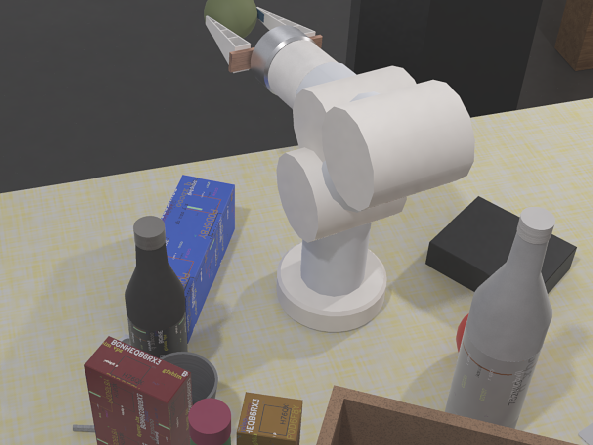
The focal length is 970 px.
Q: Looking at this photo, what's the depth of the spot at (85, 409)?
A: around 1.043 m
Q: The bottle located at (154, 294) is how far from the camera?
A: around 0.953 m
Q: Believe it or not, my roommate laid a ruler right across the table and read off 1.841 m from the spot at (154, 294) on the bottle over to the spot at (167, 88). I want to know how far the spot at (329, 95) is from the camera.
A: around 0.984 m
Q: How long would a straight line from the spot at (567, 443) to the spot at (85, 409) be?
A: around 0.505 m
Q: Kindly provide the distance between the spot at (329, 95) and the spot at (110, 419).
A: around 0.384 m
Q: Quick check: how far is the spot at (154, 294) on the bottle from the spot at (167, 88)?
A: 1.841 m
